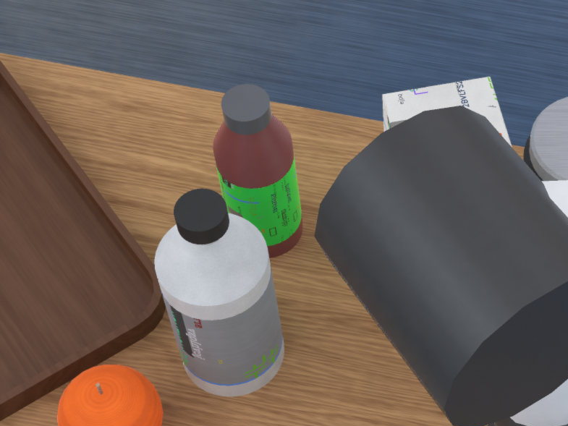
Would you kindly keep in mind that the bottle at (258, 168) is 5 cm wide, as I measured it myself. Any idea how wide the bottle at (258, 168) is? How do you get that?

Actual size ≈ 5.0 cm, as given
Answer: 5.0 cm
